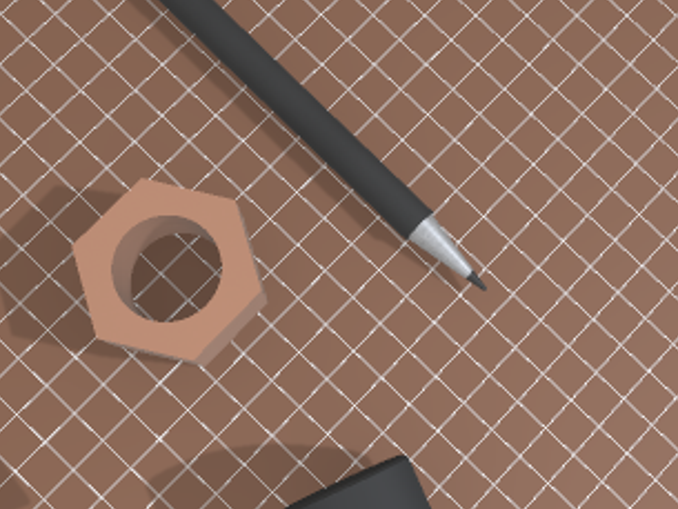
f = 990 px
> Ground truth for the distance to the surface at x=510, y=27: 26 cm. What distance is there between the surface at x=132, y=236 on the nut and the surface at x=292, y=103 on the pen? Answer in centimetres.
5.1
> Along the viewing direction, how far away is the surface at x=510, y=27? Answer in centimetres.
26
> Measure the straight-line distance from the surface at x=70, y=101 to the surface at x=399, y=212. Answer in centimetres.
8.8
